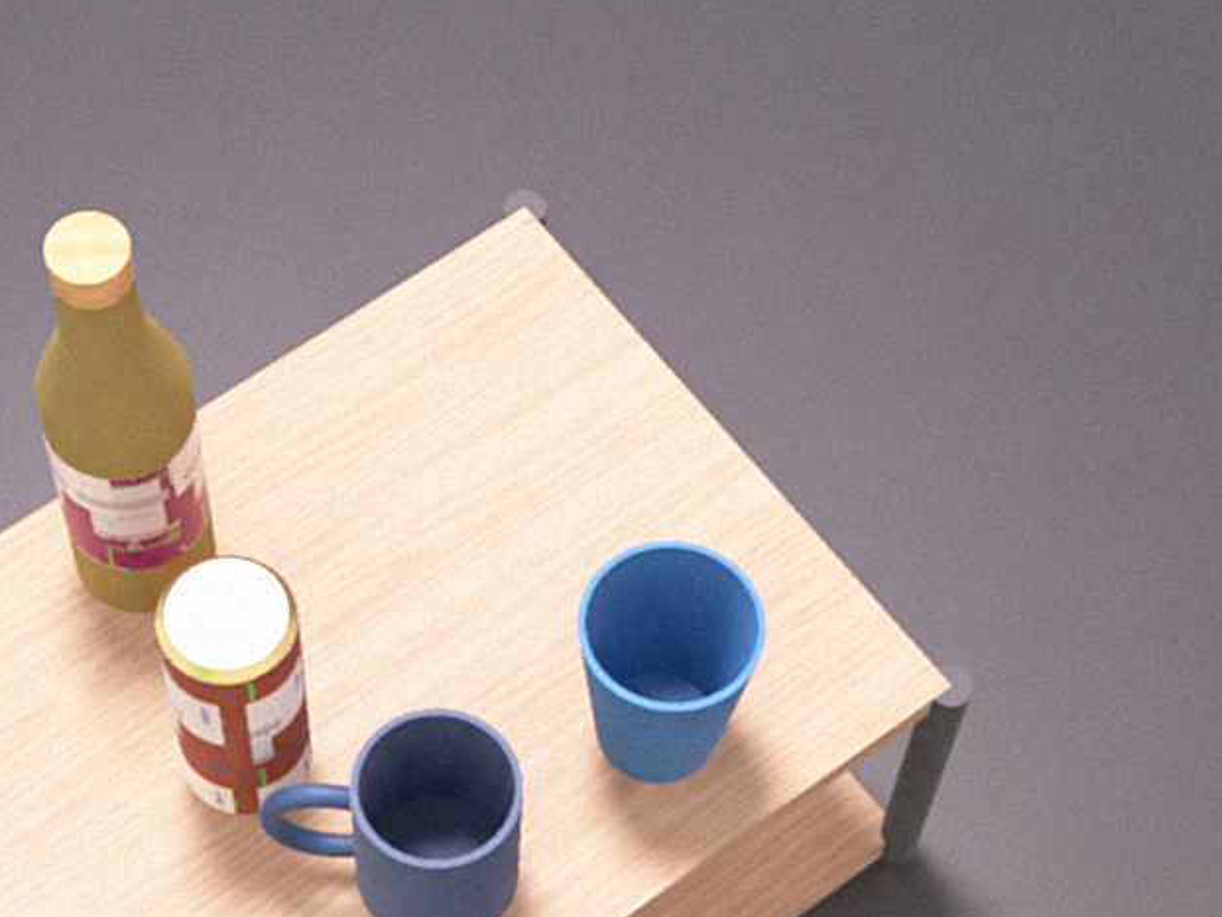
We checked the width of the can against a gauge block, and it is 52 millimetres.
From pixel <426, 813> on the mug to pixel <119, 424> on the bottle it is 210 millimetres.
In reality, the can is 52 millimetres wide.
